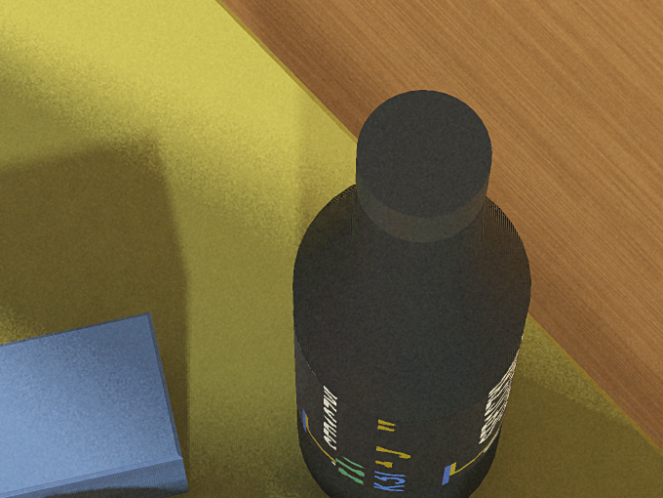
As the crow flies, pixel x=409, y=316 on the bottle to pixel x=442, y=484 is 130 millimeters.
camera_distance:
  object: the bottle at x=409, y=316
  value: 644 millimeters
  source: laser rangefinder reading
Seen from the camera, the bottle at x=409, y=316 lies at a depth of 644 millimeters.
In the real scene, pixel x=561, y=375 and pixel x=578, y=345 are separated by 505 millimeters, point to point.
